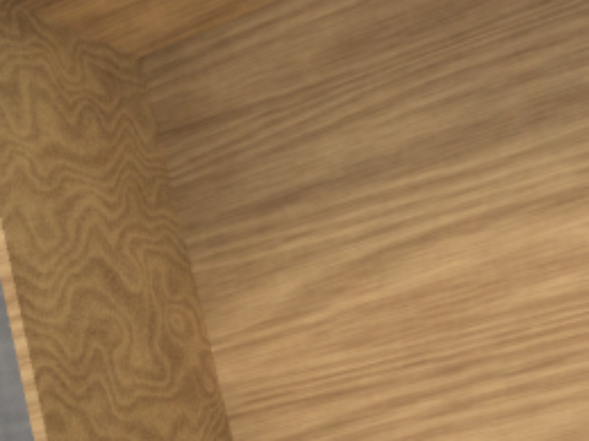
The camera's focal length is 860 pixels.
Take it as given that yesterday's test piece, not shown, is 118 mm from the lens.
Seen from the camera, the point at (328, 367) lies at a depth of 247 mm.
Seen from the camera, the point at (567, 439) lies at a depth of 219 mm.
